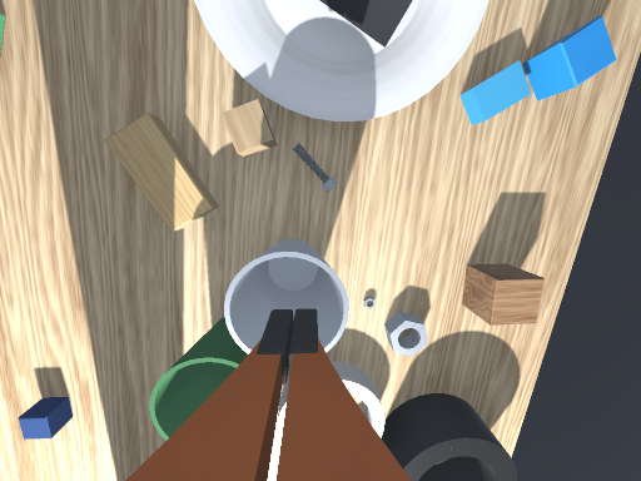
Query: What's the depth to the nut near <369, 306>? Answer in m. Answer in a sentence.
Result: The distance between the lens and the nut near <369, 306> is 0.233 m.
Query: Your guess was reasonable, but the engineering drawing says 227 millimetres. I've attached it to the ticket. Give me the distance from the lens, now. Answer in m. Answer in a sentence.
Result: The camera is separated from the nut near <369, 306> by 0.227 m.
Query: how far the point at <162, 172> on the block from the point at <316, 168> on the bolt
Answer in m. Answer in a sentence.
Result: The Euclidean distance from the point at <162, 172> on the block to the point at <316, 168> on the bolt measures 0.109 m.
